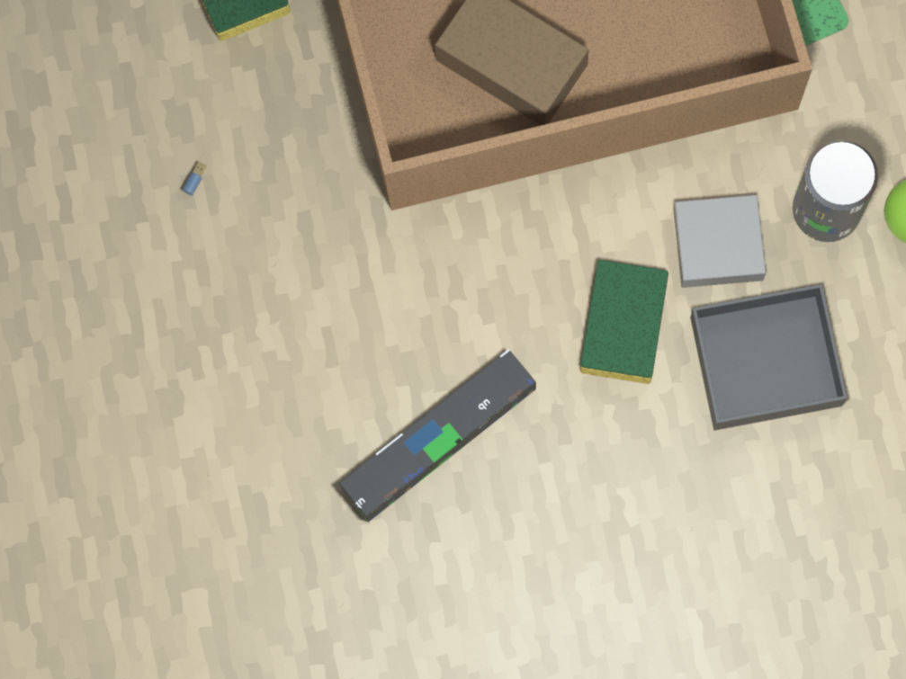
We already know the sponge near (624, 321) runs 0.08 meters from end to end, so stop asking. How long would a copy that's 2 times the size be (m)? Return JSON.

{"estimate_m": 0.16}

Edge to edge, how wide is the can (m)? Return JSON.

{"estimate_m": 0.05}

